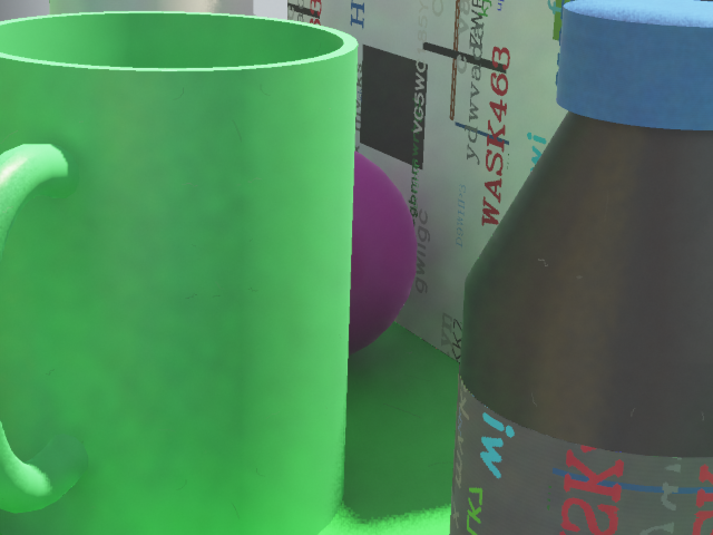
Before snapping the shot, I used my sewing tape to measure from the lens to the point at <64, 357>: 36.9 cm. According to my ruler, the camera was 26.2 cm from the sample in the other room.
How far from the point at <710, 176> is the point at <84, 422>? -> ~20.3 cm
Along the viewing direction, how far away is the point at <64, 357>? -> 36.9 cm
